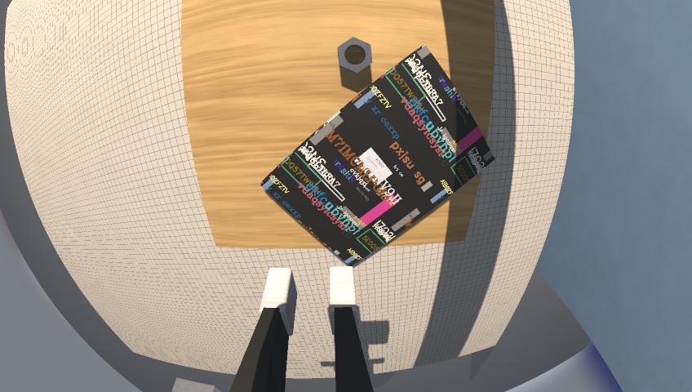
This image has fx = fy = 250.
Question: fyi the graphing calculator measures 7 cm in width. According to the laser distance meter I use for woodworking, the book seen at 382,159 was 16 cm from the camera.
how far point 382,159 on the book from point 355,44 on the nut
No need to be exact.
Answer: About 7 cm

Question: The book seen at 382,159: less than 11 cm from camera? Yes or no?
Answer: No

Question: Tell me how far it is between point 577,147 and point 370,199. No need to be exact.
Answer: About 41 cm

